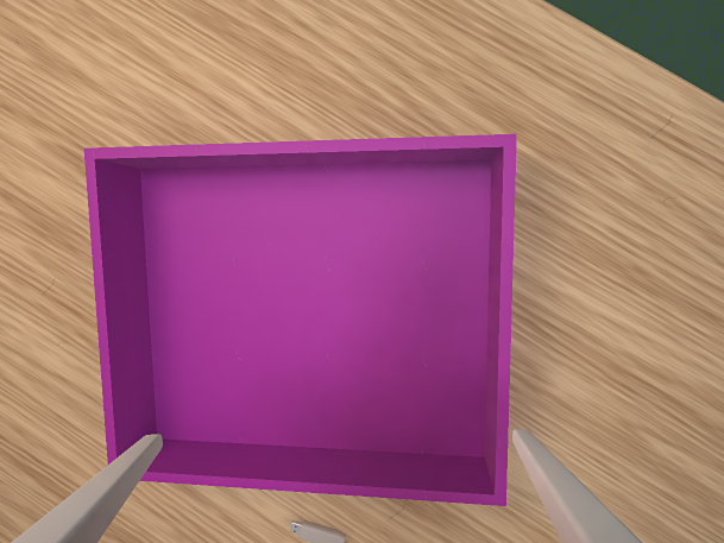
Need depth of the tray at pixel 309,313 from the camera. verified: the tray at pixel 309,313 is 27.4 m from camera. I think there's been a mix-up: it looks like 27.4cm, not 27.4 m.
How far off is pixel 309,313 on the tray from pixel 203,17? 19.9cm
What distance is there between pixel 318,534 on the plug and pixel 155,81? 31.9cm
